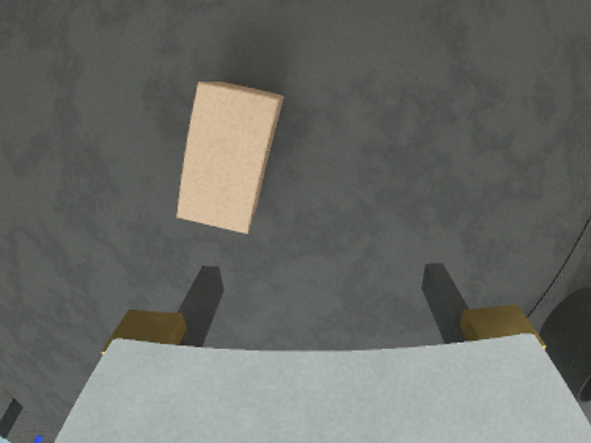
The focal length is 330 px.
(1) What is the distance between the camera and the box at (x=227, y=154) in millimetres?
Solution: Approximately 155 mm.
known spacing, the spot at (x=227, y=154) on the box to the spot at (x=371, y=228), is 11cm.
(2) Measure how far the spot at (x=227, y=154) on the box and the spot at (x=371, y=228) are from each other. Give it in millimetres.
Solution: Straight line: 110 mm.
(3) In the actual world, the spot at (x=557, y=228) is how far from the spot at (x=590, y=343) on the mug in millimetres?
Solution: I get 112 mm.
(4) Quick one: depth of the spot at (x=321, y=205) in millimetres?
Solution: 209 mm from the camera.
